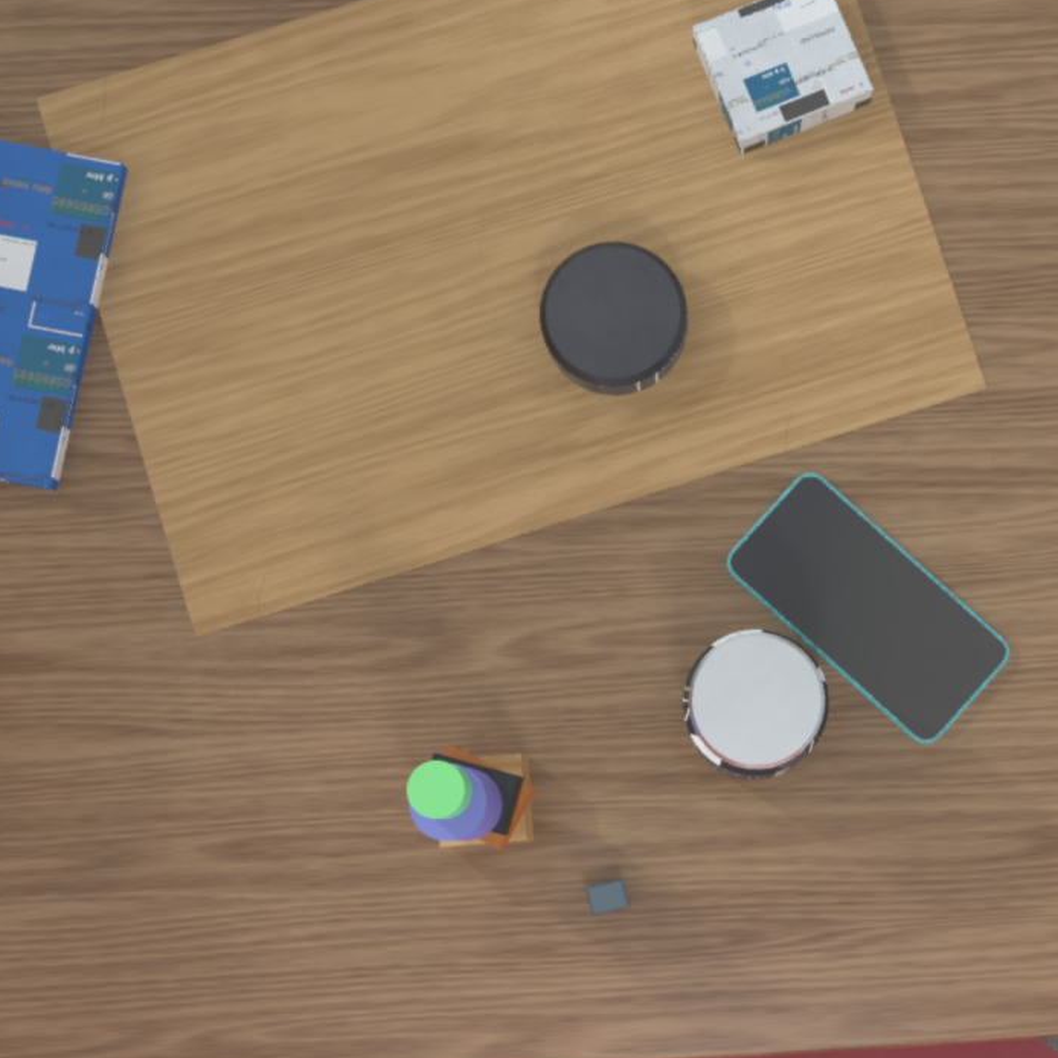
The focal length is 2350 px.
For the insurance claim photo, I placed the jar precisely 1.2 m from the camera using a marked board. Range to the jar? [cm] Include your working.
Distance from the camera = 120.0 cm (as stated)
No estimate is needed, so the answer is 120.0 cm.
